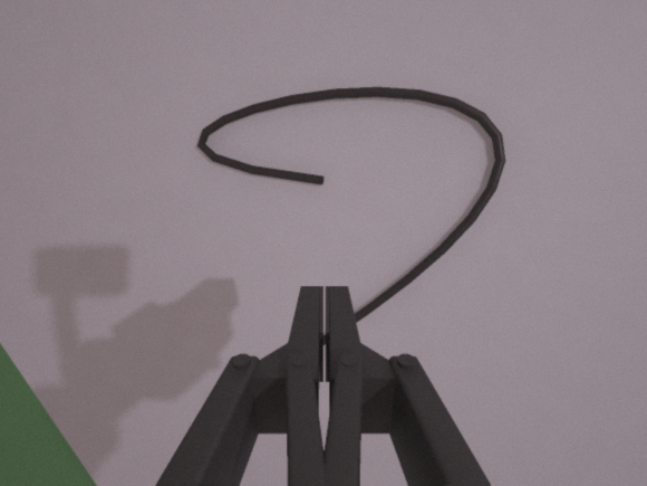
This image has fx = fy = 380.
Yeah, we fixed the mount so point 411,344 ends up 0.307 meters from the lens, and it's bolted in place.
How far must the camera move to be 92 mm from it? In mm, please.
215 mm.
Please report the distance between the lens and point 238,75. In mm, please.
297 mm.
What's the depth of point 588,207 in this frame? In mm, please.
256 mm.
